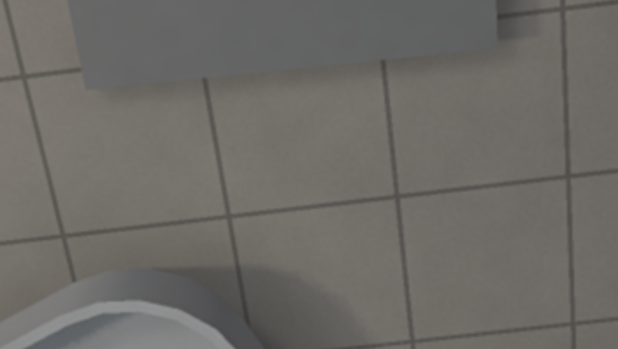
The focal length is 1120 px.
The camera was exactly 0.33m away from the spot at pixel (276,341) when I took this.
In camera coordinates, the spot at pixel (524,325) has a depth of 0.33m.
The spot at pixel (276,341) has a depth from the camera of 0.33m.
